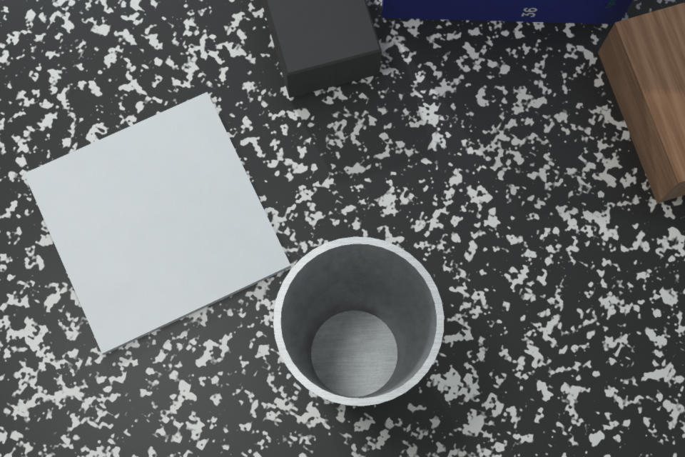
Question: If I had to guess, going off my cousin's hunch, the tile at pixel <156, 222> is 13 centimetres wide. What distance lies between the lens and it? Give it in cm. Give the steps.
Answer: Physical size ≈ 10.3 cm
Opposite edges: (63, 264), (248, 178)
Size in pixels = √((248 − 63)² + (264 − 178)²) = 204 px
Focal length ≈ 1130 px
Distance = focal length × physical size ÷ size in pixels = 1130 × 10.3 ÷ 204 = 57.1 cm
